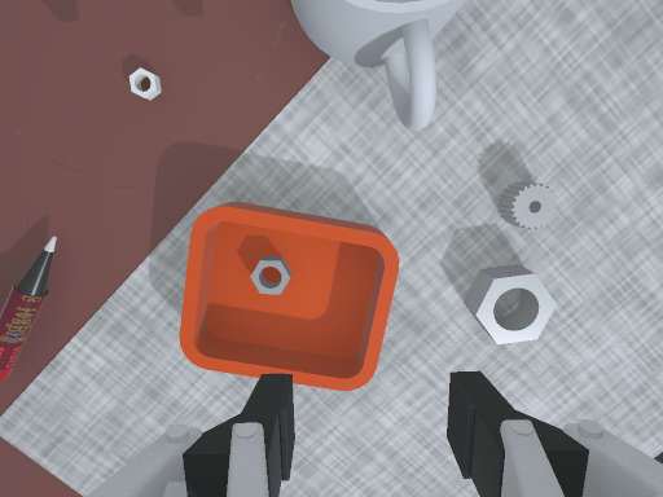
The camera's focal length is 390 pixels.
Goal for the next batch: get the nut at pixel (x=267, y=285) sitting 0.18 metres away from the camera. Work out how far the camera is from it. 0.221 metres
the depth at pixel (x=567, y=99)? 0.21 metres
